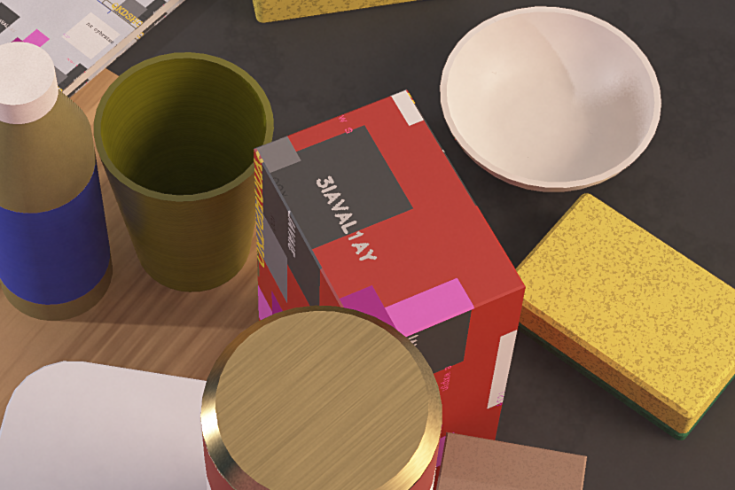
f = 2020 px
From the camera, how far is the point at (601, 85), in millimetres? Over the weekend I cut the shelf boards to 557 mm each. around 964 mm
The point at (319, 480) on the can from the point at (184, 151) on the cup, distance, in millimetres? around 391 mm
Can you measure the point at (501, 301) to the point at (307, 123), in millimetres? around 256 mm
